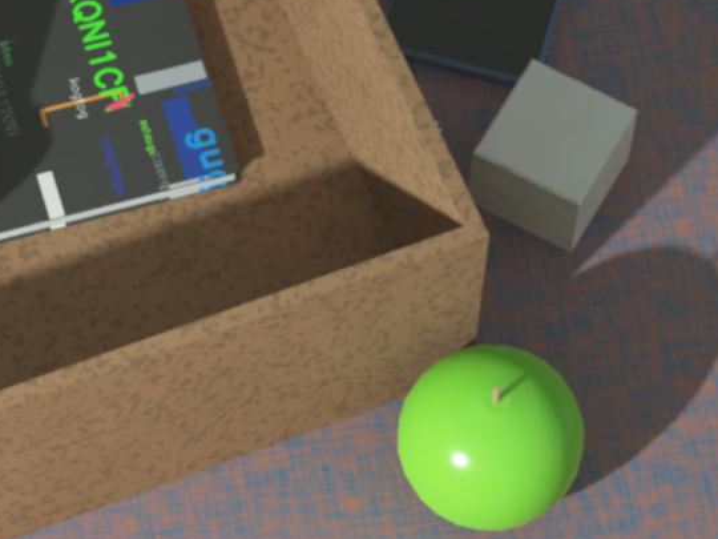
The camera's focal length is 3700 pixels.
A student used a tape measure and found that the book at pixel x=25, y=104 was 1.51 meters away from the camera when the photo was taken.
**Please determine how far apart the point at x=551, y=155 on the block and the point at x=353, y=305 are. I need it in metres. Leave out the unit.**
0.14

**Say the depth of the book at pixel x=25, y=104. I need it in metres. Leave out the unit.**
1.51

